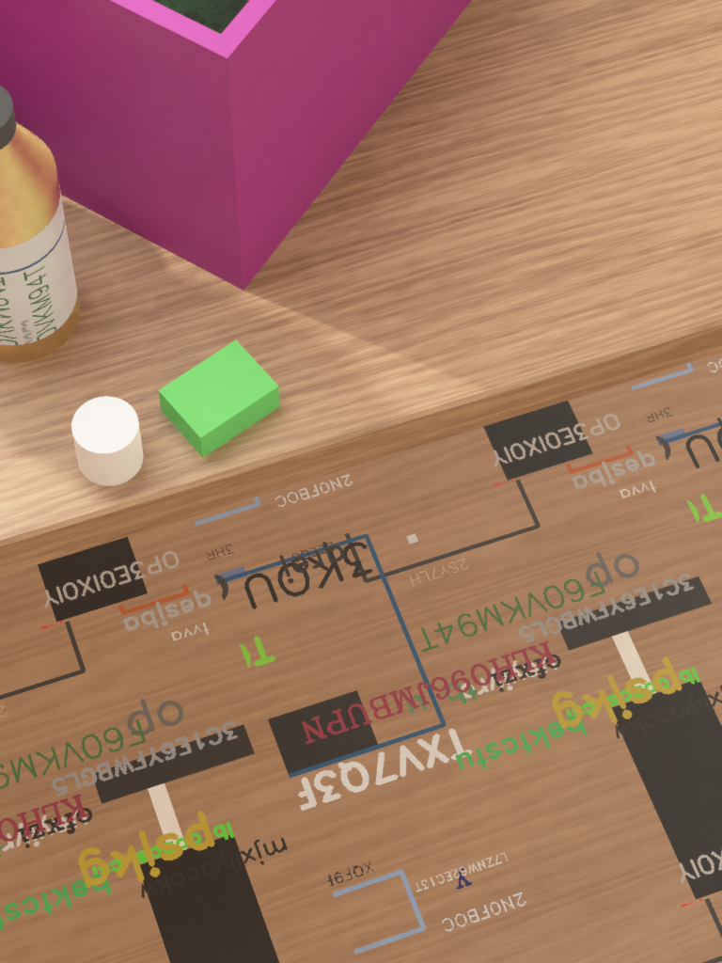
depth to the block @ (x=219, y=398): 1.13 m
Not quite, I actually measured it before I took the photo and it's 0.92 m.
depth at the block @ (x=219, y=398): 0.92 m
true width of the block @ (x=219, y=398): 0.038 m
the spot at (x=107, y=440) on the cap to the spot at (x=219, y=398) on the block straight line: 0.047 m
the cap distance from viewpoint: 0.9 m
